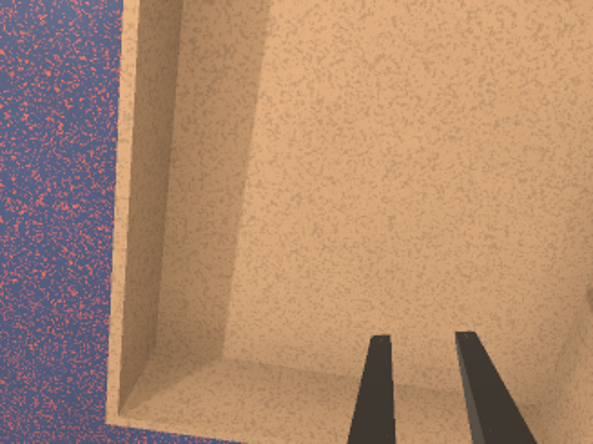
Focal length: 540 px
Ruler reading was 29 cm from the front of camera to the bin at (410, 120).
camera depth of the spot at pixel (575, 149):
28.5 cm
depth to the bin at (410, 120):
29 cm
